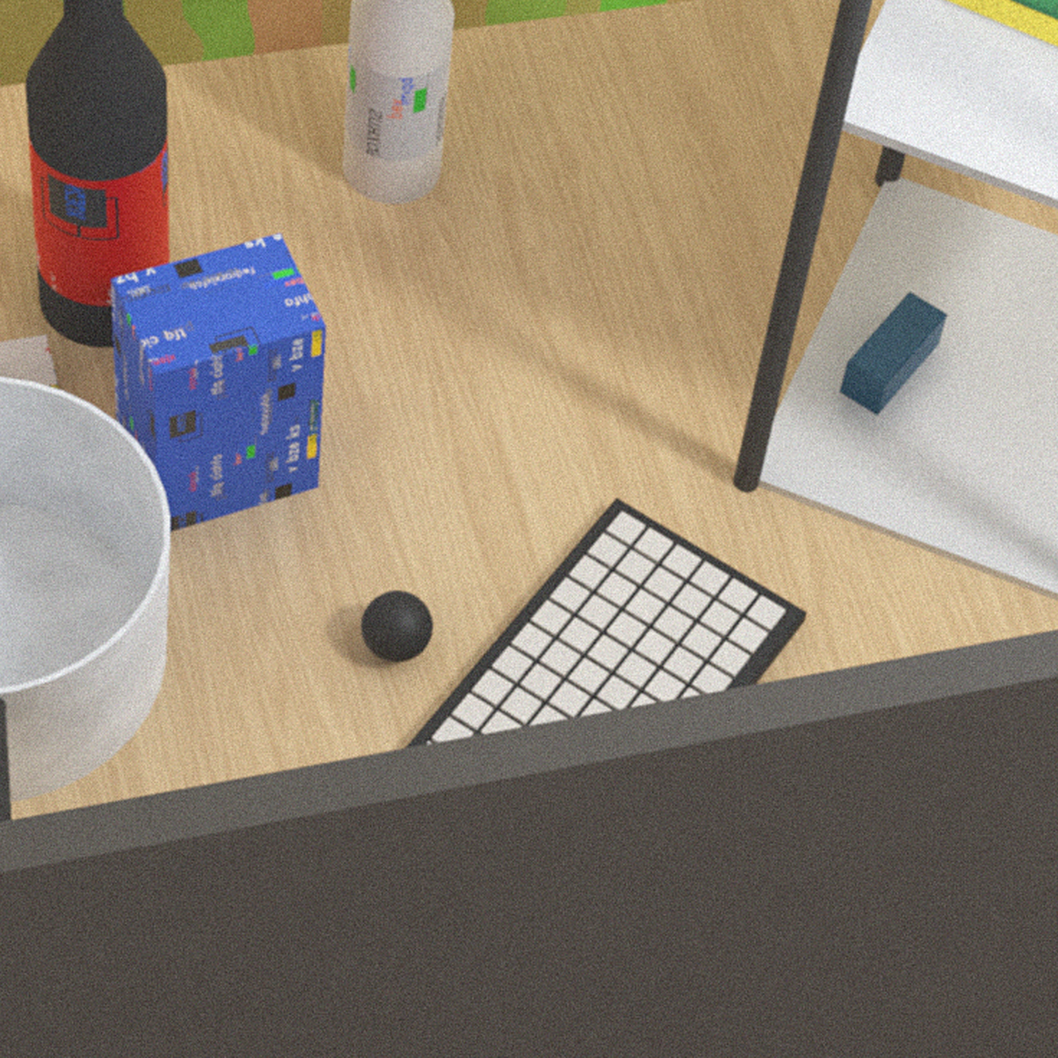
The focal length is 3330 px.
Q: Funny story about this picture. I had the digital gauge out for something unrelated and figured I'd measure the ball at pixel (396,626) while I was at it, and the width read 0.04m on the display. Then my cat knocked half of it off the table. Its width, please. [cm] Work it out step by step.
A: Physical size: about 4.0 cm (given)
So the width is 4.0 cm.
